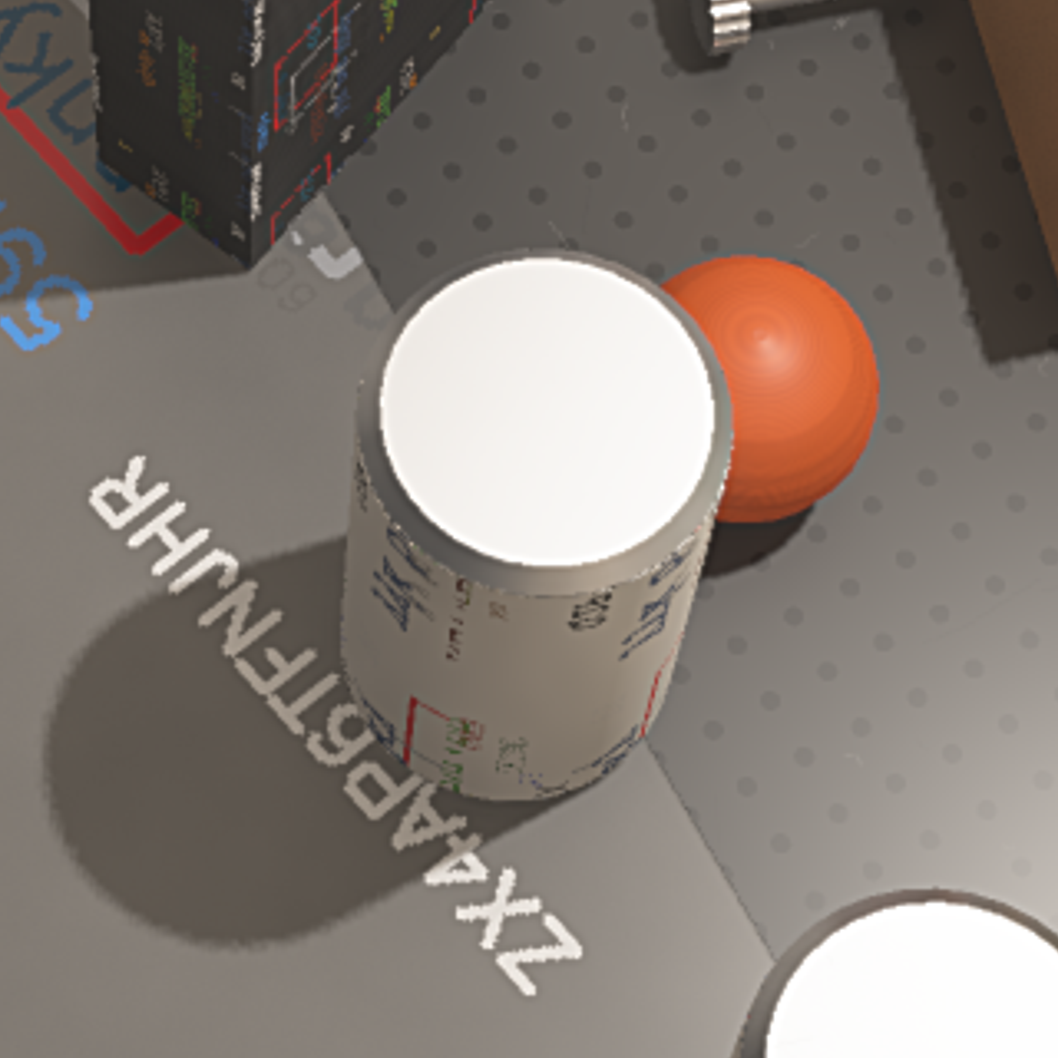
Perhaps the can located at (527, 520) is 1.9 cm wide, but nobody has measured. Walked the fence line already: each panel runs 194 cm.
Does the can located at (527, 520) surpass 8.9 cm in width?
no

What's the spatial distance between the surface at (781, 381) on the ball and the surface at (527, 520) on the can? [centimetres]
~10.6 cm

